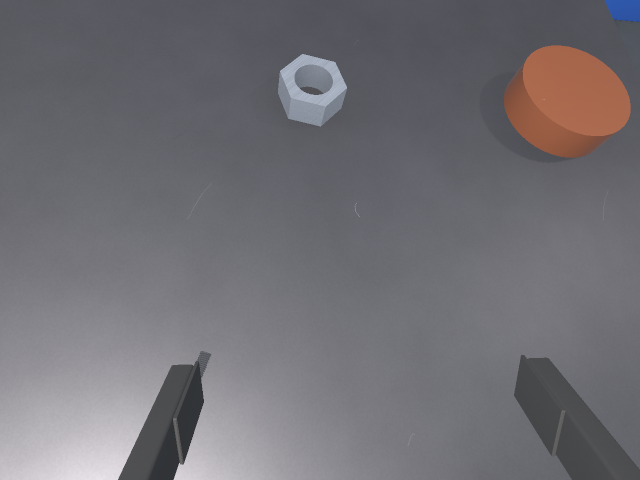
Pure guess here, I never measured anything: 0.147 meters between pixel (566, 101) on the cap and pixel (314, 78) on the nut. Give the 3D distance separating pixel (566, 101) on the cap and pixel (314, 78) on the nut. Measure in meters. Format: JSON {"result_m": 0.116}
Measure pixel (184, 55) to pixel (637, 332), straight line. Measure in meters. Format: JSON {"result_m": 0.227}
